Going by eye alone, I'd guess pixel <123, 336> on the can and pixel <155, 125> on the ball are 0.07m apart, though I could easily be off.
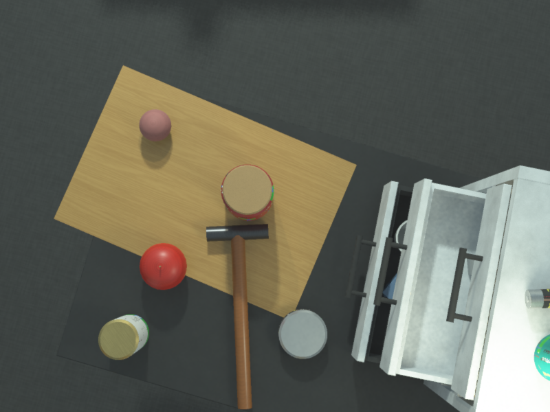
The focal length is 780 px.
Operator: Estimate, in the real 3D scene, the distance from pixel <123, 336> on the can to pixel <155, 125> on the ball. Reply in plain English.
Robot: Looks like 0.37m.
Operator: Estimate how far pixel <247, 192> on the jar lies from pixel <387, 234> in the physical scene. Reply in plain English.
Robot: Straight line: 0.25m.
